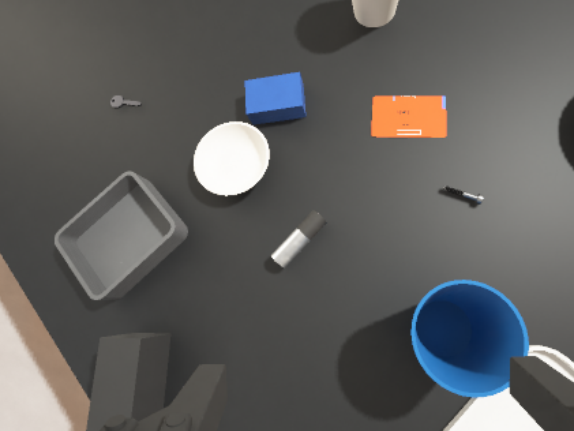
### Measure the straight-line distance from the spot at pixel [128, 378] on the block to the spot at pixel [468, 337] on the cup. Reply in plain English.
I get 33.3 cm.

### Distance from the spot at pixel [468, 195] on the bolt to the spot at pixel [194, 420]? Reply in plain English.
Close to 36.3 cm.

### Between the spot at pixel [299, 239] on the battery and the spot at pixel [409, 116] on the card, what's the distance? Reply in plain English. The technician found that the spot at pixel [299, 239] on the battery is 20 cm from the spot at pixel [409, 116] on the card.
No need to estimate: it's 20 cm.

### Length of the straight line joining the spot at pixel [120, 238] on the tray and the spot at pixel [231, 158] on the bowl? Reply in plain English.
I get 16.9 cm.

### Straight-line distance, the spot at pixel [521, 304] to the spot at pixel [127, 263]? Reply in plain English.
I get 44.4 cm.

